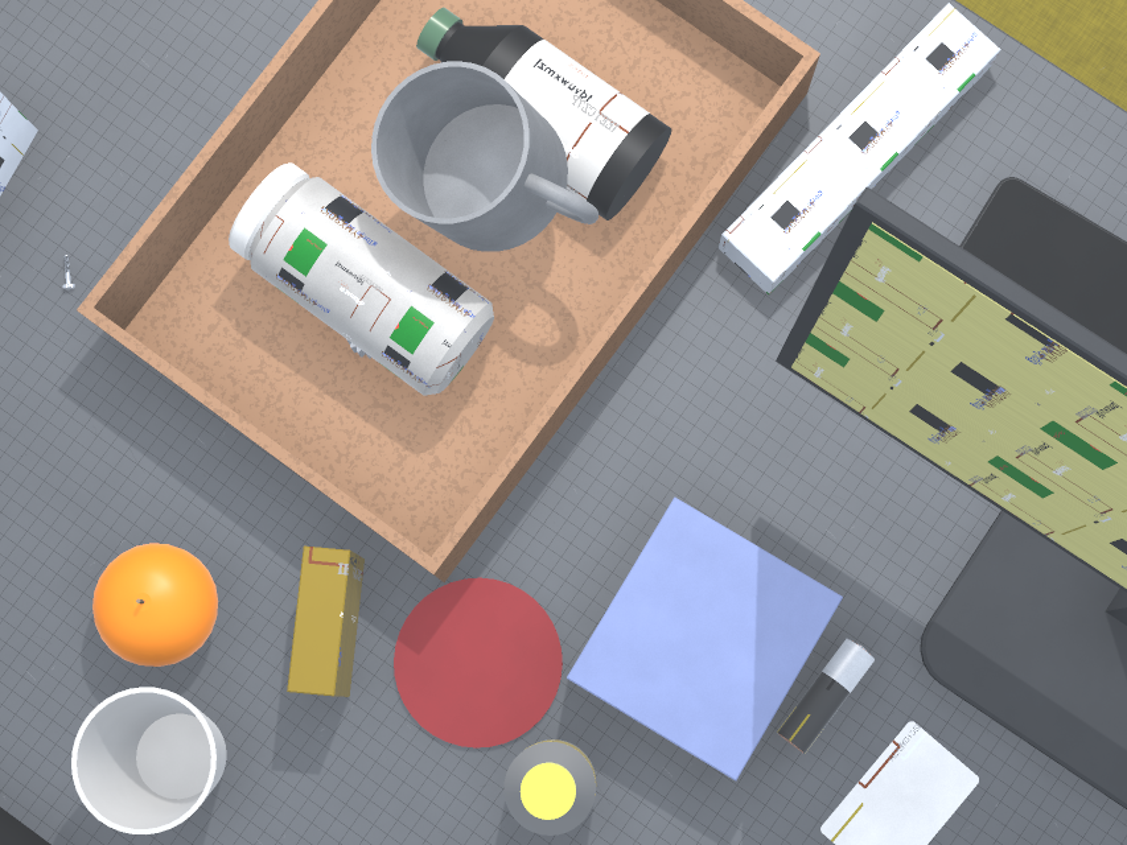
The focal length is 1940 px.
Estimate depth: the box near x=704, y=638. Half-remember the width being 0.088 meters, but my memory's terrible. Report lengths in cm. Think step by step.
Actual span ~ 11.2 cm
Endpoints: (620, 588), (789, 688)
Apparent span = sqrt((789 - 620)**2 + (688 - 588)**2) = 196 px
Distance = focal length * actual span / apparent span = 1940 * 11.2 / 196 = 110.9 cm
